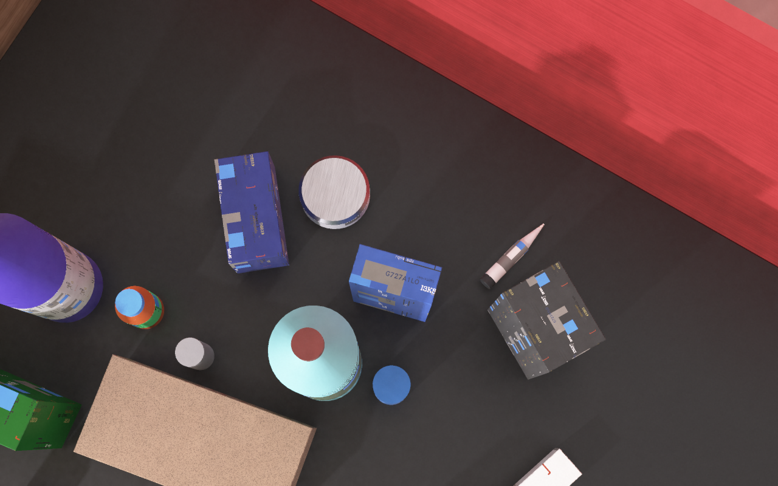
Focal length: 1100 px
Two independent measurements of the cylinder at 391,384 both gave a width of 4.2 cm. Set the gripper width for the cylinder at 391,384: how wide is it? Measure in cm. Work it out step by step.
Physical size ≈ 4.2 cm (as stated)
There's nothing to calculate: the width is 4.2 cm.
